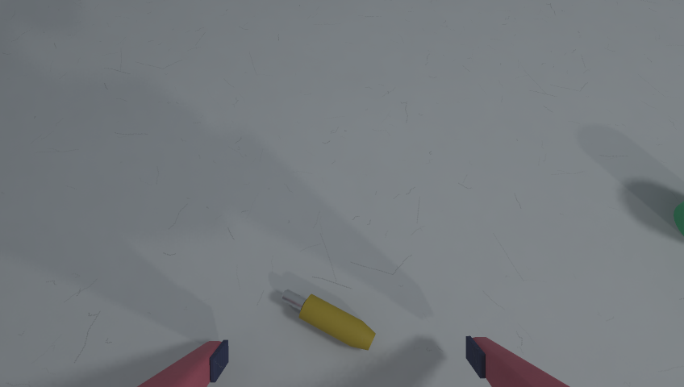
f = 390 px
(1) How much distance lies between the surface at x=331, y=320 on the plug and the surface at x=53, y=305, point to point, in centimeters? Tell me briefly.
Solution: Roughly 11.7cm.
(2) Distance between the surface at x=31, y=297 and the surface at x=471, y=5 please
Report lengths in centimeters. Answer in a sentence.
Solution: That's roughly 36.5cm.
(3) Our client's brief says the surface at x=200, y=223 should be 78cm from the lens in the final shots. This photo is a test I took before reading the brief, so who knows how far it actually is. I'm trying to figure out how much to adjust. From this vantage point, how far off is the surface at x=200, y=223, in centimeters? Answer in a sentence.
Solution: It's about 19.2cm away.
